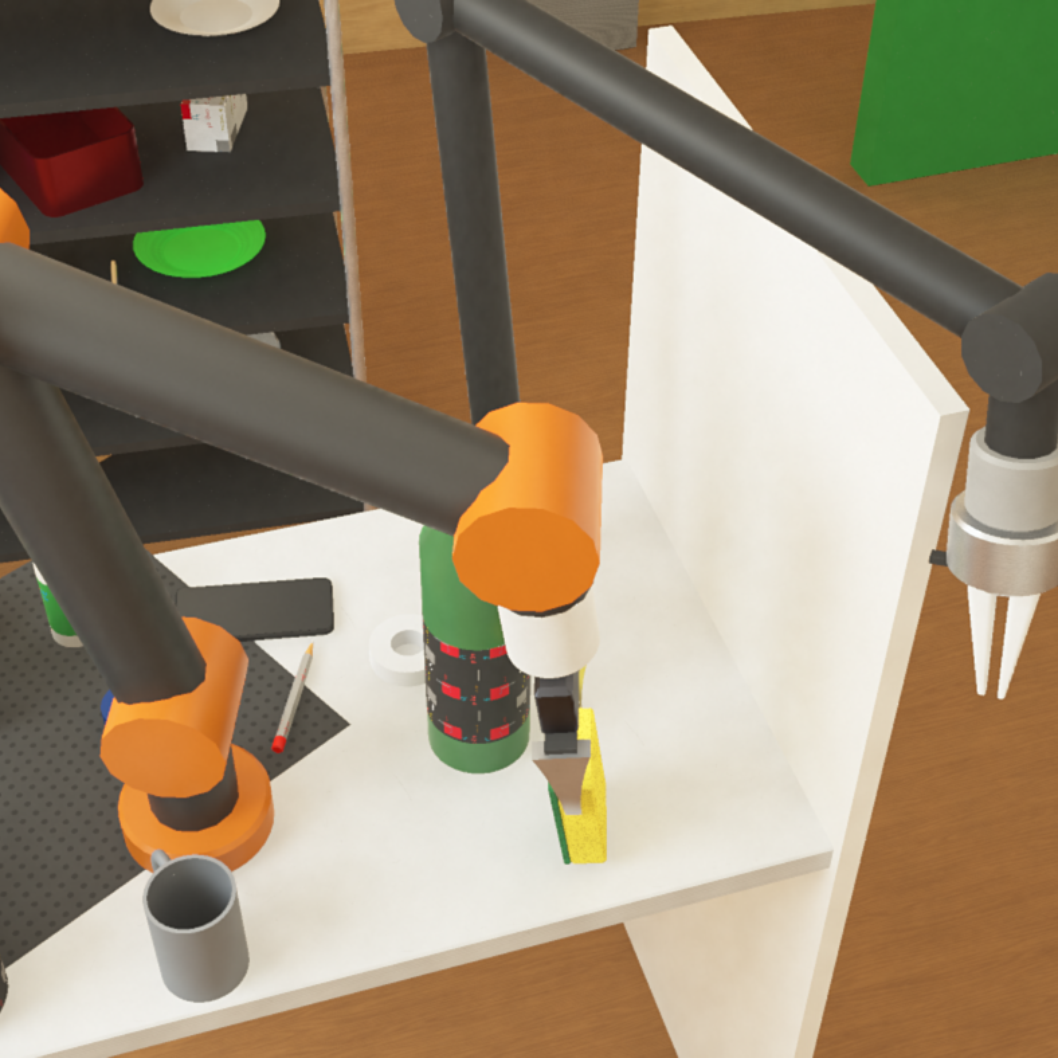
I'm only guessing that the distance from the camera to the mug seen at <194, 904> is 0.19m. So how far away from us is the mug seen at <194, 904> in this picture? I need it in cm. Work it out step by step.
Real span ≈ 6.4 cm
Edge pixels: (150, 931), (240, 914)
Span in the image = √((240 - 150)² + (931 - 914)²) = 92 px
Focal length ≈ 1710 px
Depth = focal length × real span / span in the image = 1710 × 6.4 / 92 = 119.0 cm
